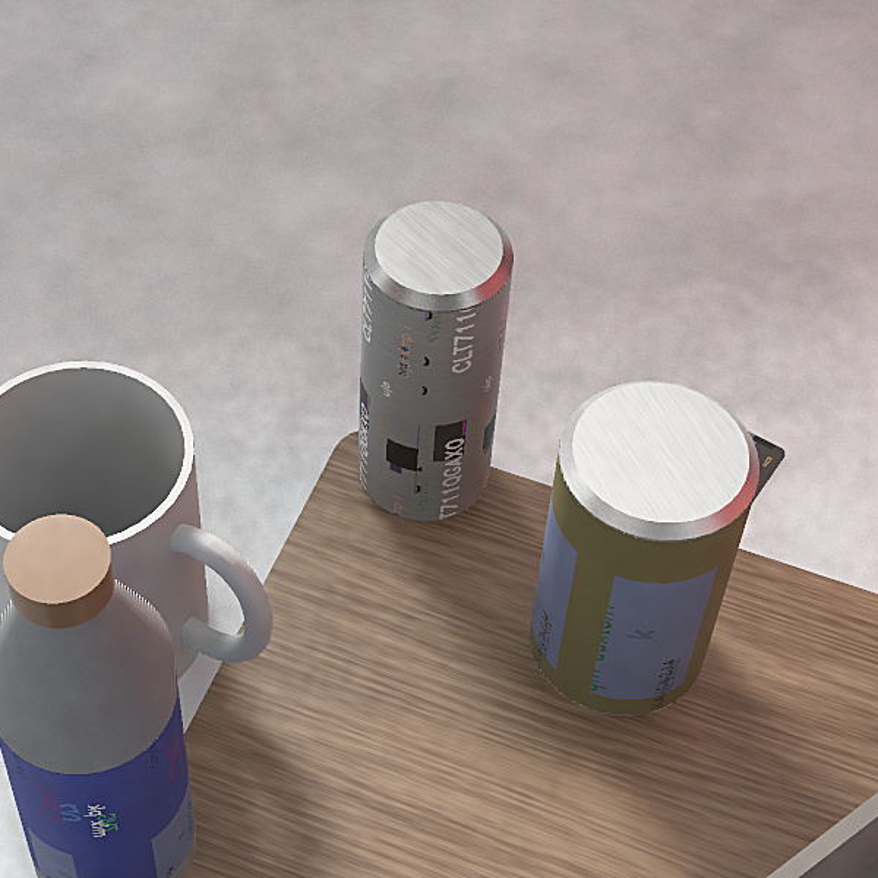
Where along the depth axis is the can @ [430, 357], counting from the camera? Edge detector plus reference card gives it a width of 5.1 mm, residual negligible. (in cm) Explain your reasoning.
5.1 mm can't be right, so I'll go by the picture.
Physical size ≈ 5.1 cm
Opposite edges: (360, 358), (500, 364)
Size in the image = √((500 - 360)² + (364 - 358)²) = 140 px
Focal length ≈ 1890 px
Distance = focal length × physical size / size in the image = 1890 × 5.1 / 140 = 68.8 cm
